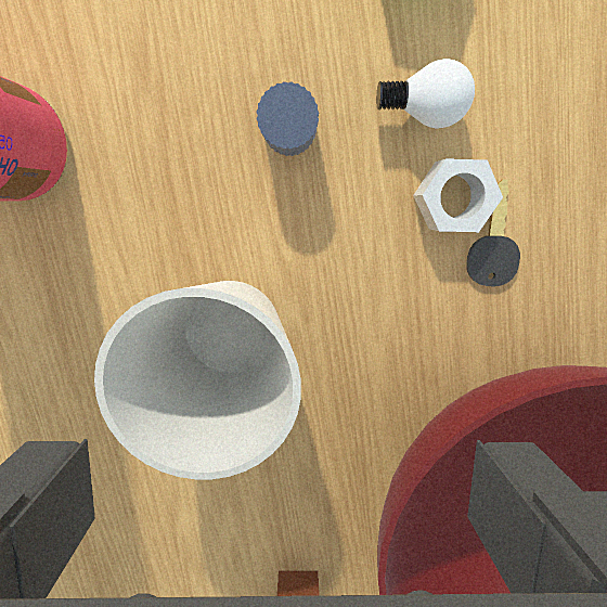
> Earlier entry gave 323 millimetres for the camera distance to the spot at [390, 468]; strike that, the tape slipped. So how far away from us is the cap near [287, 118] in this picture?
Maybe 178 millimetres.
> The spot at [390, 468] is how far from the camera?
Close to 250 millimetres.
